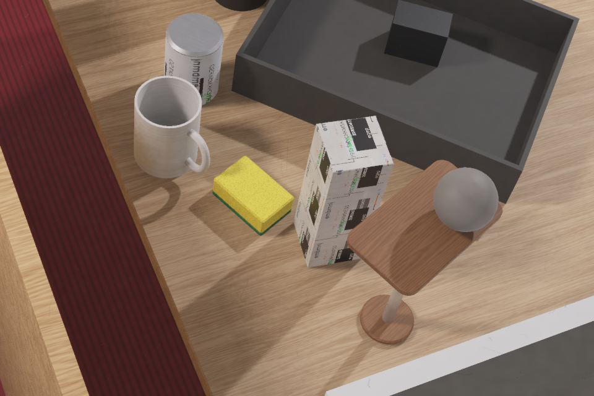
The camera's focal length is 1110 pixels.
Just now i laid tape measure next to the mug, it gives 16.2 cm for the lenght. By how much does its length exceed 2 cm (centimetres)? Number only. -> 14.2
